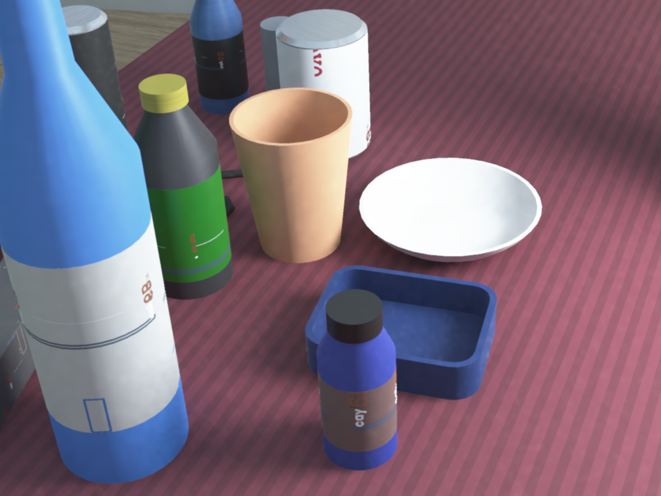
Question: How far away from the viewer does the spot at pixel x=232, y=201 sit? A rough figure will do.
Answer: 81 cm

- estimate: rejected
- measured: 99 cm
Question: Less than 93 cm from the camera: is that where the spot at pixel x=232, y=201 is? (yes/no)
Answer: no

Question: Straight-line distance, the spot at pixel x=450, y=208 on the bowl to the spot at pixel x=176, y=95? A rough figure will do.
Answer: 30 cm

